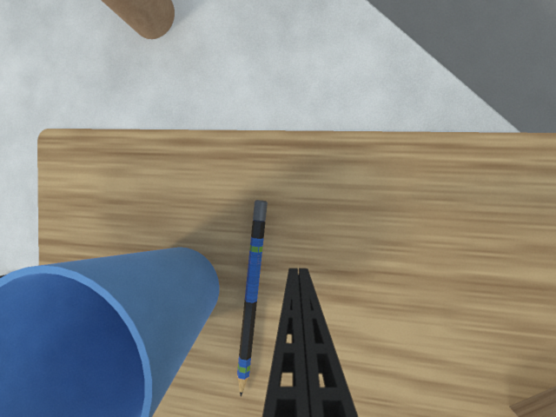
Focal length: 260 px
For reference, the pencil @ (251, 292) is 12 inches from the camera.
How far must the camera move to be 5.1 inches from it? Going by the figure you gave, it's 6.9 inches.
